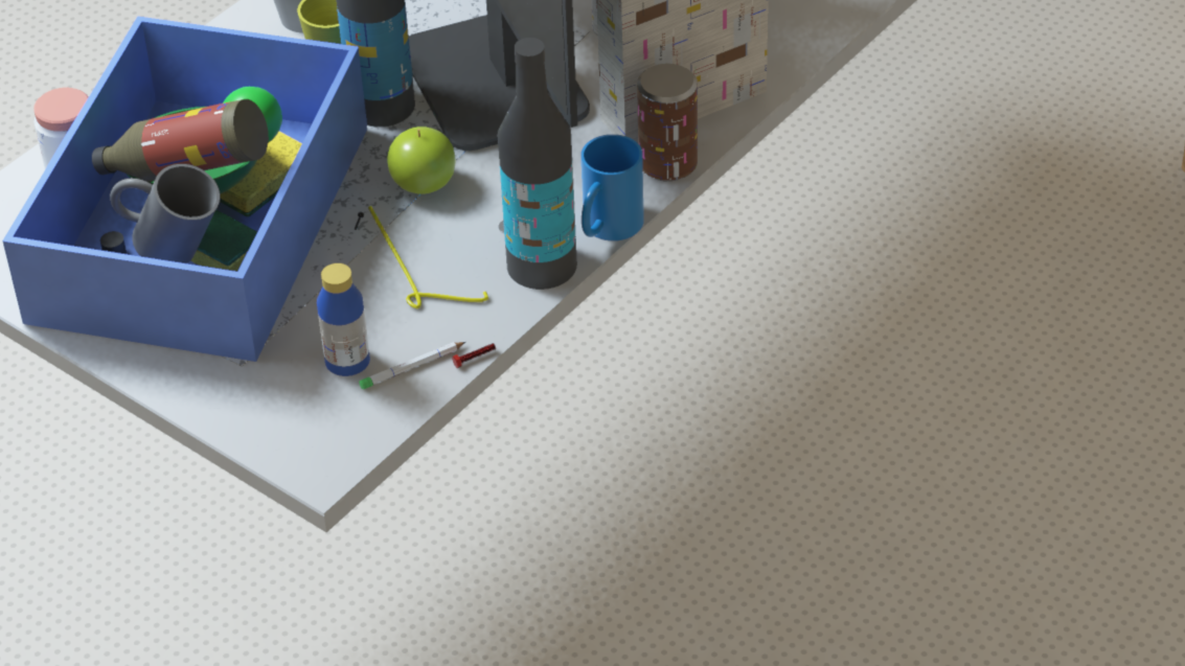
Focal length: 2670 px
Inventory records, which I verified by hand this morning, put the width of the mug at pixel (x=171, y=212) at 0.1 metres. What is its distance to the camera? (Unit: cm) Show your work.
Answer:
Physical span ≈ 10.0 cm (from the question)
Edge pixels: (134, 228), (218, 202)
Span in pixels = √((218 − 134)² + (228 − 202)²) = 88 px
Distance from the camera = focal length × physical span ÷ span in pixels = 2670 × 10.0 ÷ 88 = 303.4 cm
